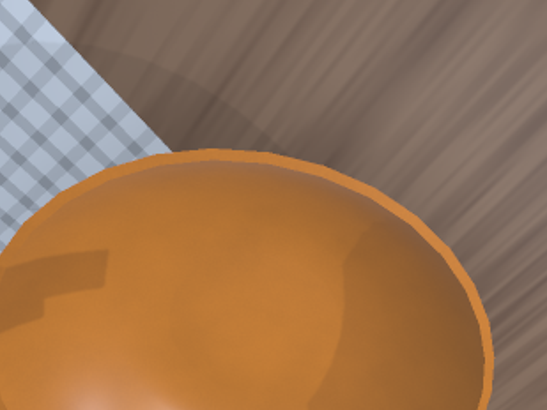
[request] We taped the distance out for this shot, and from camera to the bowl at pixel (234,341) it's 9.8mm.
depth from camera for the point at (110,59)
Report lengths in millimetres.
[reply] 158mm
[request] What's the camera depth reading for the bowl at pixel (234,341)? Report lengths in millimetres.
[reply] 9.8mm can't be right. It looks like about 189mm.
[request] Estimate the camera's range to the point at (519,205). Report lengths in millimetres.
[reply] 162mm
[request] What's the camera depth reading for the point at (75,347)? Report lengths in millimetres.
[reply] 177mm
